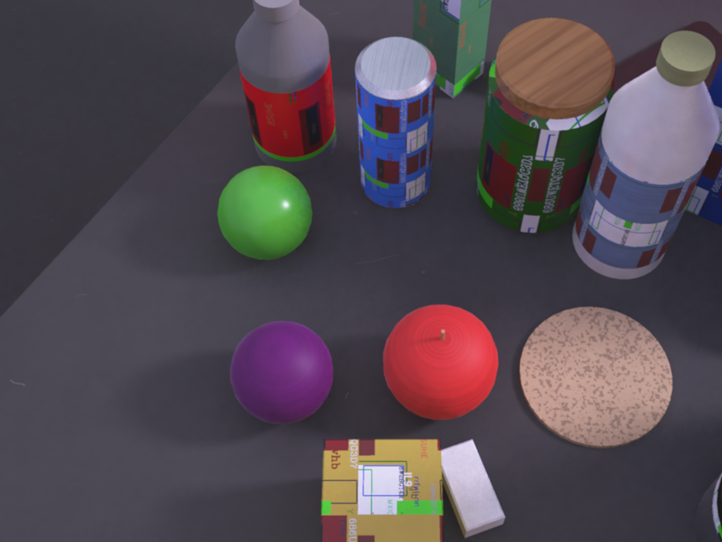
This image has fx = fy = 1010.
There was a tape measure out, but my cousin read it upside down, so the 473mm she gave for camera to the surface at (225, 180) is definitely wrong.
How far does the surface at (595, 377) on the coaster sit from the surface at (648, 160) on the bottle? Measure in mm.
159mm
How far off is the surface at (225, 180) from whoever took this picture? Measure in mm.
772mm
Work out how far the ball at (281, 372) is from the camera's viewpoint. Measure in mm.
622mm
